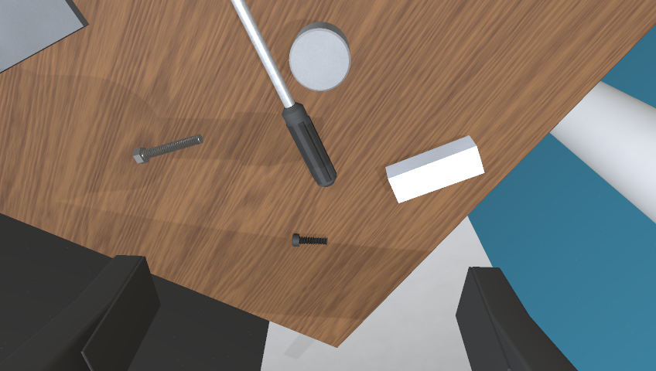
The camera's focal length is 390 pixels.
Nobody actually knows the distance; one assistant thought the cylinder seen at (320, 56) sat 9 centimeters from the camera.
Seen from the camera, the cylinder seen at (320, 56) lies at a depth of 19 centimeters.
